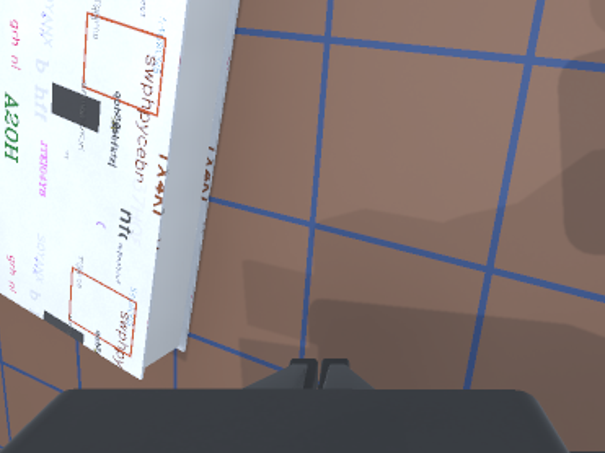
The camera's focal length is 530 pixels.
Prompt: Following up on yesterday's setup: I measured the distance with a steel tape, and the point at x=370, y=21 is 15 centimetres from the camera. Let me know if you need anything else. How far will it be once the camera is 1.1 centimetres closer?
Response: 13.9 centimetres

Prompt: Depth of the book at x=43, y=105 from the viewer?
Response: 19.4 centimetres

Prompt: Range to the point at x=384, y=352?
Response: 17.7 centimetres

